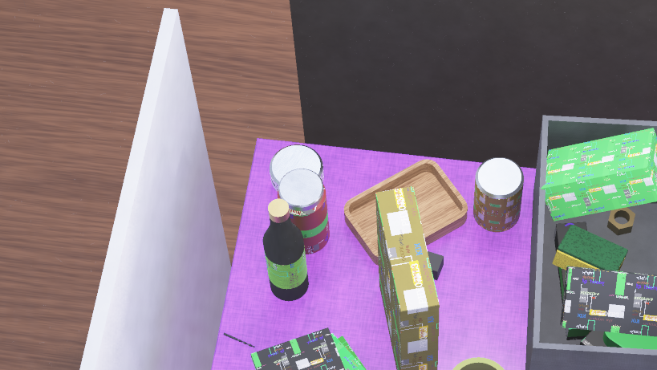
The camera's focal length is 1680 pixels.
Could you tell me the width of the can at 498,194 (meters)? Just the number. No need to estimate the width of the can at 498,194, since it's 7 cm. 0.07
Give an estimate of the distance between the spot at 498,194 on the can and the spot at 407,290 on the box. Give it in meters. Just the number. 0.33
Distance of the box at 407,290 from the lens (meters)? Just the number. 2.23
